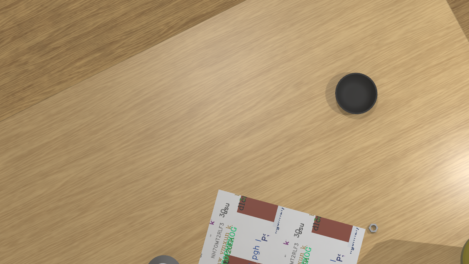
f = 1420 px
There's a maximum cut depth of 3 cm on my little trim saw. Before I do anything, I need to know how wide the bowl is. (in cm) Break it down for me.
Depth ≈ 279.6 cm
Edge pixels: (341, 78), (371, 108)
Apparent size = √((371 - 341)² + (108 - 78)²) = 42 px
Real size = depth · apparent size / focal length = 279.6 · 42 / 1420 = 8.3 cm
